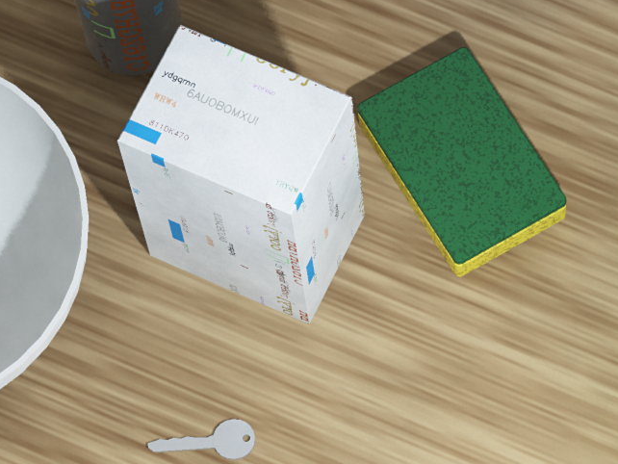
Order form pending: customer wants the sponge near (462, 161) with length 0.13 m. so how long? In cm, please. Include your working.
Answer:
Distance from the camera ≈ 169.7 cm
Endpoints: (408, 76), (516, 245)
Size in the image = √((516 − 408)² + (245 − 76)²) = 201 px
Focal length ≈ 3220 px
Actual size = distance from the camera × size in the image ÷ focal length = 169.7 × 201 ÷ 3220 = 10.6 cm
